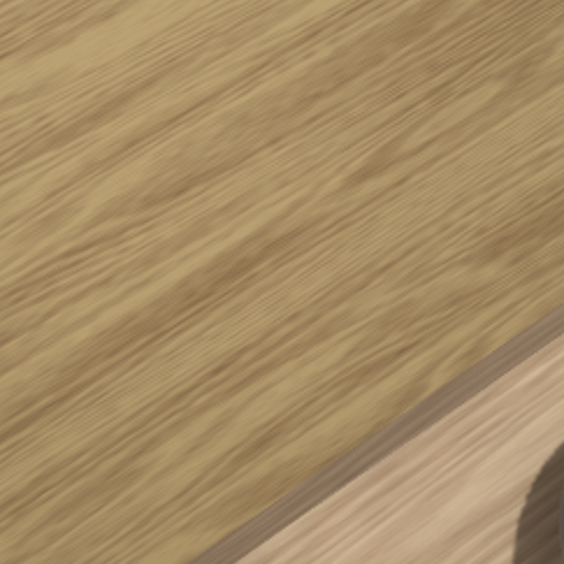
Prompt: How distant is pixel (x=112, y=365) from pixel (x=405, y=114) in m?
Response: 0.474 metres.

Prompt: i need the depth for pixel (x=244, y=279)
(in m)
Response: 0.963 metres.

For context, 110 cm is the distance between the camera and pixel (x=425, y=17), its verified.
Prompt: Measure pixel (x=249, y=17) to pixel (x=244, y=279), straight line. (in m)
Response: 0.326 metres.

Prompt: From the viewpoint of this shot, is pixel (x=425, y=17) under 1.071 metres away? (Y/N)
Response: N.

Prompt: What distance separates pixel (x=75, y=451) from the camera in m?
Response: 0.916 metres.

